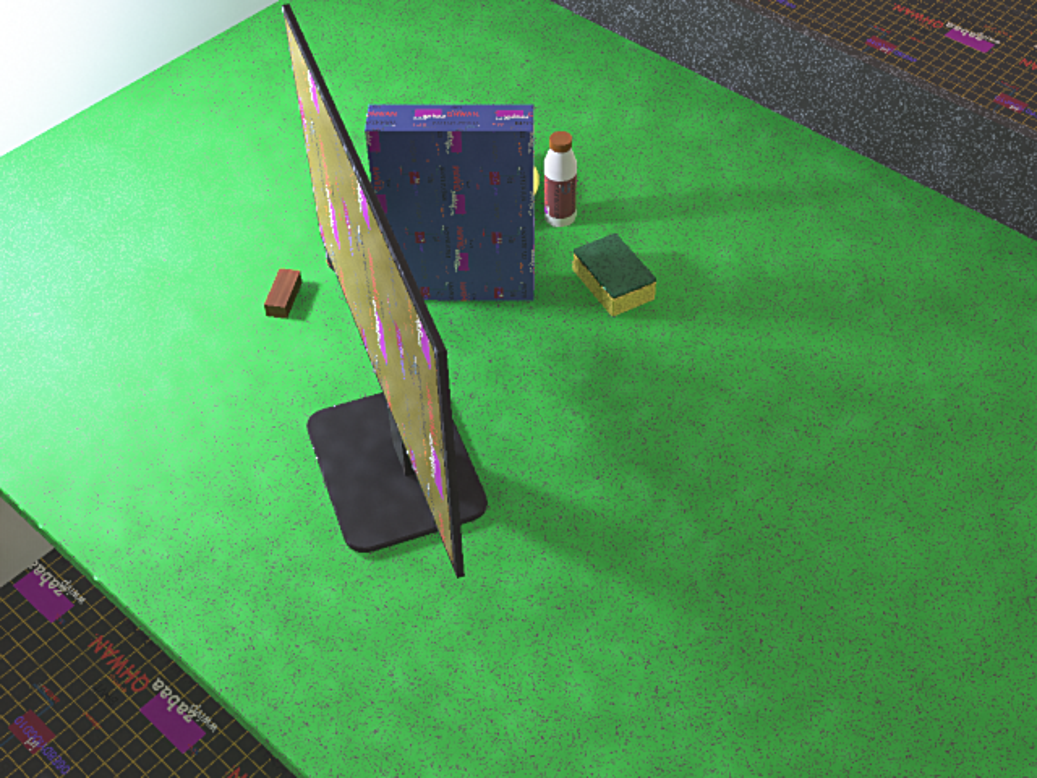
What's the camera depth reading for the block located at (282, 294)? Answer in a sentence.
The camera is 1.76 m from the block located at (282, 294).

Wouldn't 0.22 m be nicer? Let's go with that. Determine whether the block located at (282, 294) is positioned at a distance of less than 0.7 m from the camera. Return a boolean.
false

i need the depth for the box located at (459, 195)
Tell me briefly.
Around 1.64 m.

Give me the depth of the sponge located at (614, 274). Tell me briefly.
1.75 m or so.

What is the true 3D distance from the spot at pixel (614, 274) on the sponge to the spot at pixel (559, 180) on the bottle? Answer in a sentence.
I get 0.16 m.

